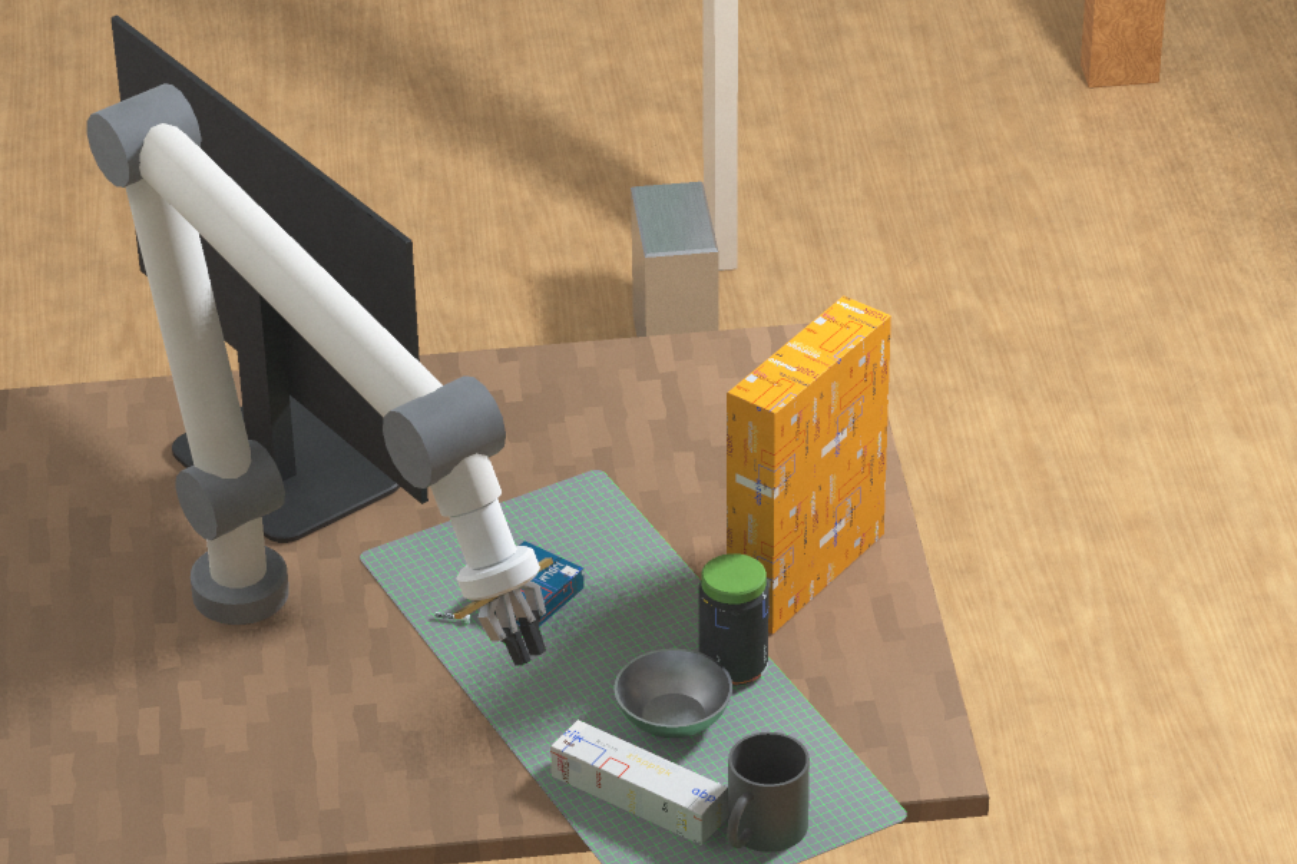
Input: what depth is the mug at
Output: 12.7 feet.
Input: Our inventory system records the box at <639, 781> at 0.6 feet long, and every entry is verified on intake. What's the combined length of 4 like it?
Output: 2.4 feet.
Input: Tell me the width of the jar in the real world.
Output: 0.2 feet.
